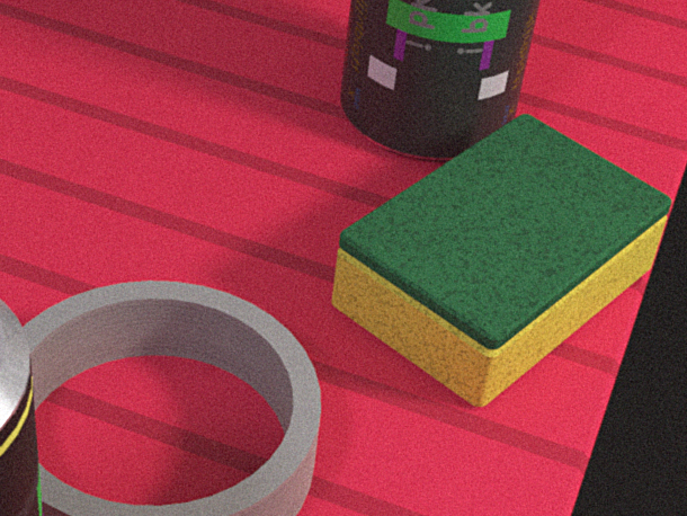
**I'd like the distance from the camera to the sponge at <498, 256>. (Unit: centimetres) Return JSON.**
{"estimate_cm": 44}

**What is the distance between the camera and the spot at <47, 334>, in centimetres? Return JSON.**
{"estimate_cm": 41}

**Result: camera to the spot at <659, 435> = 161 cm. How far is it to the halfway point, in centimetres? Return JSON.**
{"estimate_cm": 80.5}

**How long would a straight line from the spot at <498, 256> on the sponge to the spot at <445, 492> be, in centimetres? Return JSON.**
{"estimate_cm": 7.6}

